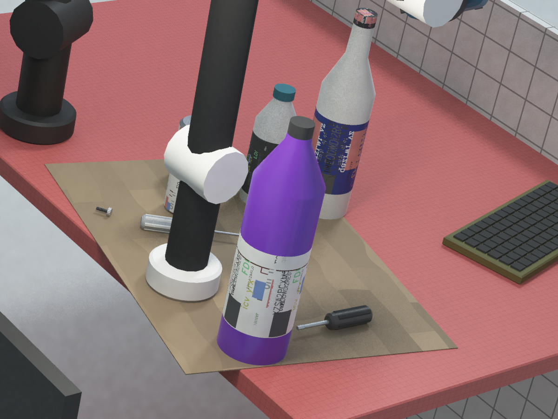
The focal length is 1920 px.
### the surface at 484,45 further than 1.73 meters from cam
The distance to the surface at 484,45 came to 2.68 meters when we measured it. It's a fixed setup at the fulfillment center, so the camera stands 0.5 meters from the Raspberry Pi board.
yep

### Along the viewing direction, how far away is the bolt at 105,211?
about 2.24 meters

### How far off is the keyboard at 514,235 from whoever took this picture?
about 2.37 meters

